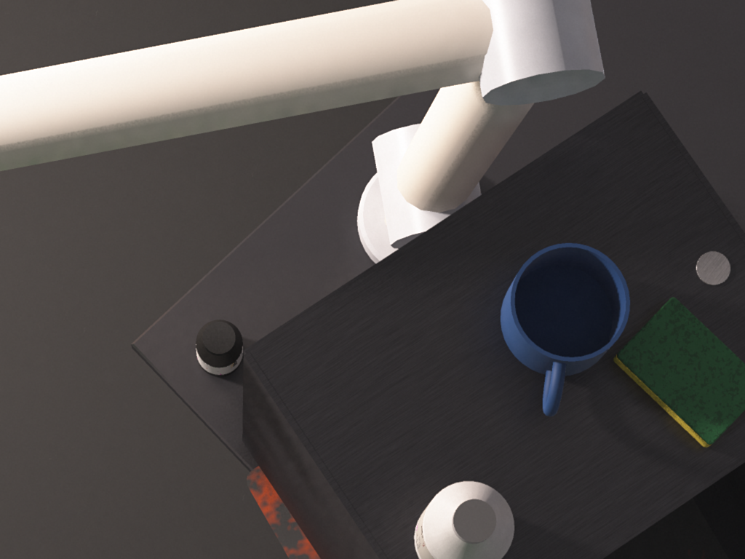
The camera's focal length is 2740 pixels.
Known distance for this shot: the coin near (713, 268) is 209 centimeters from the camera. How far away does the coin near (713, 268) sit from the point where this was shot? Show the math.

Depth ≈ 209.0 cm, as given
No estimate is needed, so the answer is 209.0 cm.
